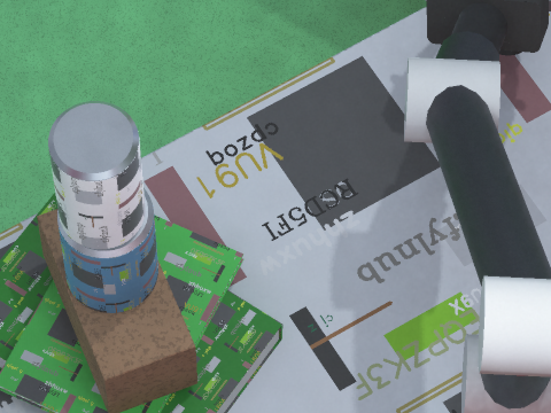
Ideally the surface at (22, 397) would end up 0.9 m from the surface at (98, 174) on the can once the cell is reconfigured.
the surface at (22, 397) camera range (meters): 2.2
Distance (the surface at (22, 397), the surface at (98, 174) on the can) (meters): 0.3
